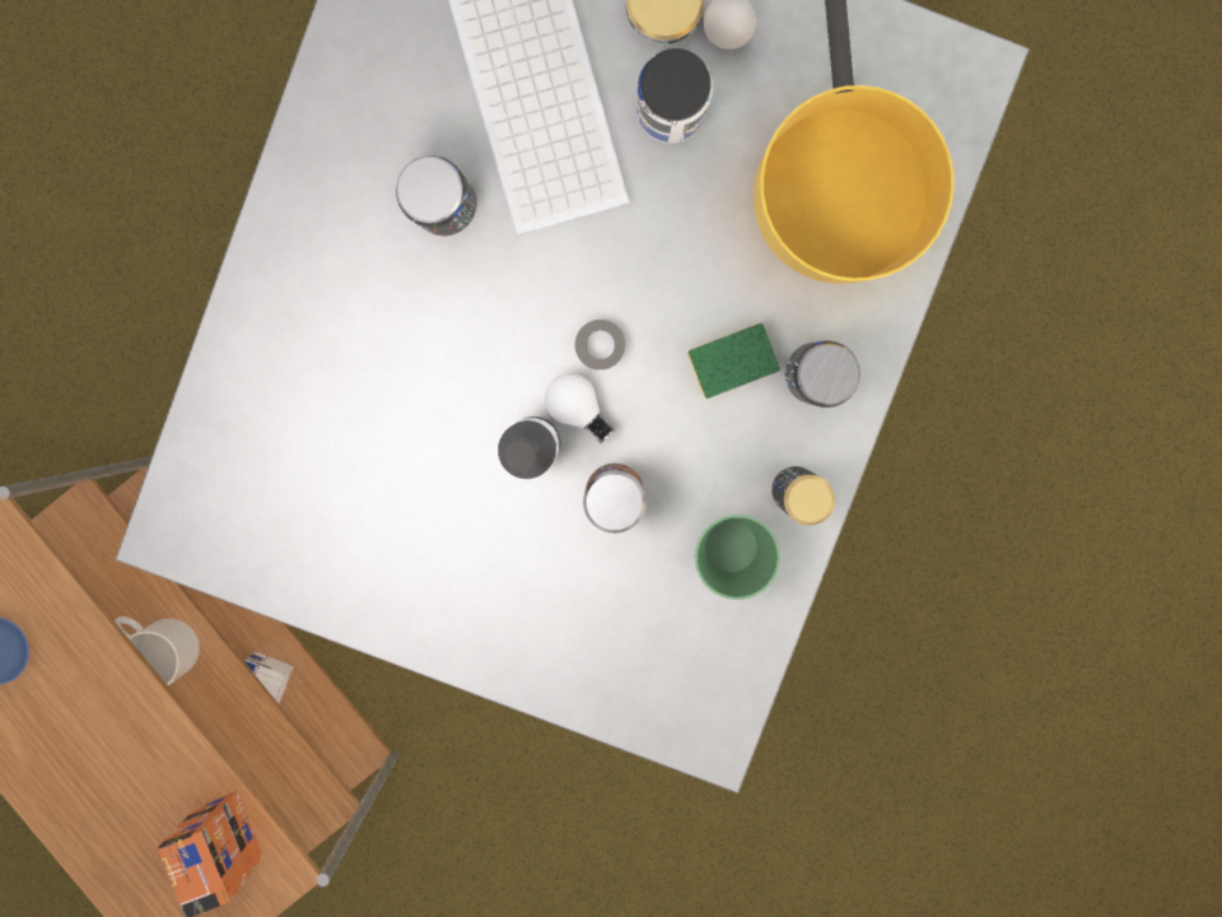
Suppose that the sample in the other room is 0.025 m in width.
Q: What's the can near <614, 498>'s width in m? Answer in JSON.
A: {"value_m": 0.06}
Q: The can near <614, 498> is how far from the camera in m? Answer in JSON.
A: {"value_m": 1.56}
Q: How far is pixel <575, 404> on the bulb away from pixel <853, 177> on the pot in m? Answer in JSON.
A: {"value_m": 0.4}
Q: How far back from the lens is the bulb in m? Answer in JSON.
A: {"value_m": 1.62}
